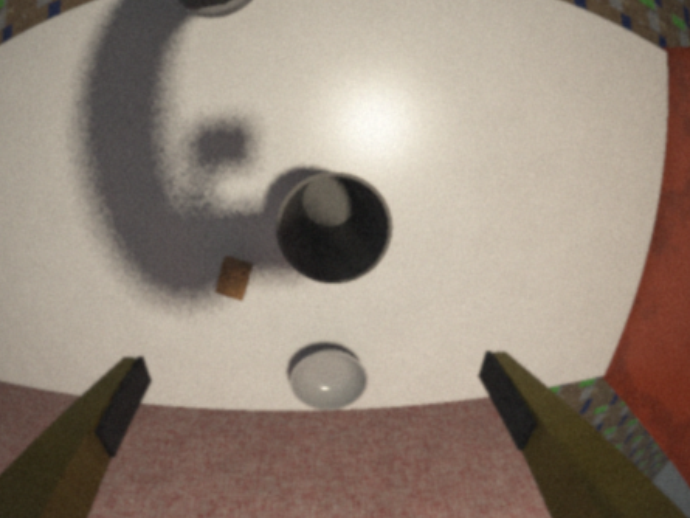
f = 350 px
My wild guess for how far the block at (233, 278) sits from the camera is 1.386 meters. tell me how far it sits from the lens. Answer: Estimated at 0.361 meters.
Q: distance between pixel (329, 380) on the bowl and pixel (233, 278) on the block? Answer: Straight line: 0.187 meters.
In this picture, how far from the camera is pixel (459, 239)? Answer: Around 0.385 meters.
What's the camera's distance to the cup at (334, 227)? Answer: 0.36 meters or so.
